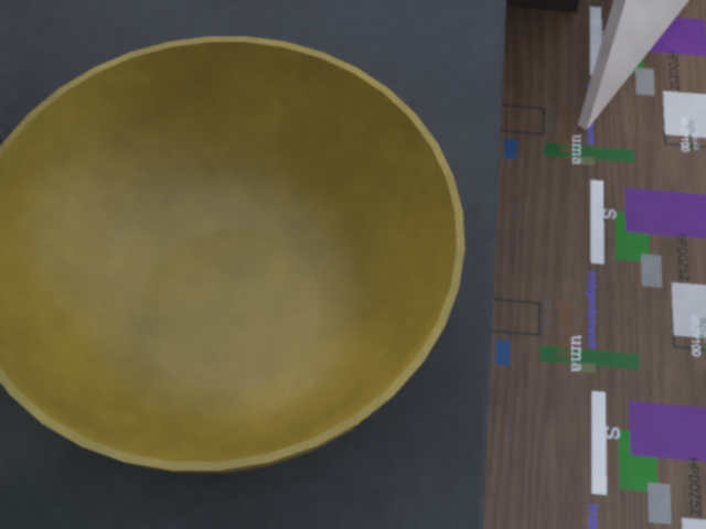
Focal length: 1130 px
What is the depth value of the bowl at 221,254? 490mm
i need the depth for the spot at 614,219 1456mm
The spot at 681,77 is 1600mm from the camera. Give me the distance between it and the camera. 1600mm
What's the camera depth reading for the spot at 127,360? 472mm
